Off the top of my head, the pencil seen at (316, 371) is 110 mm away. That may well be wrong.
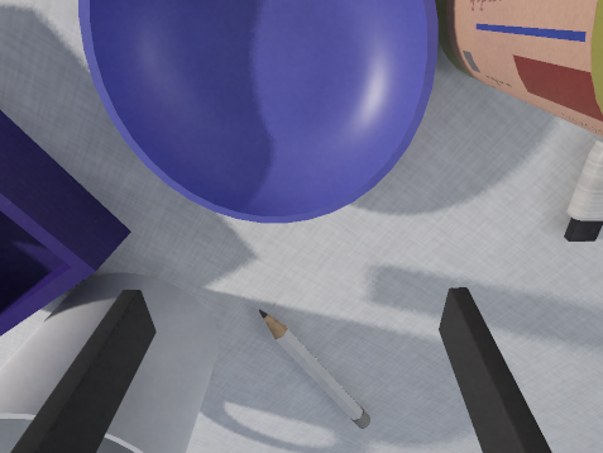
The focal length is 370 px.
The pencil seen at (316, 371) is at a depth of 206 mm.
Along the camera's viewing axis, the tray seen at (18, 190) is 142 mm out.
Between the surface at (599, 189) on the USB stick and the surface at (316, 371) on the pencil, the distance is 162 mm.
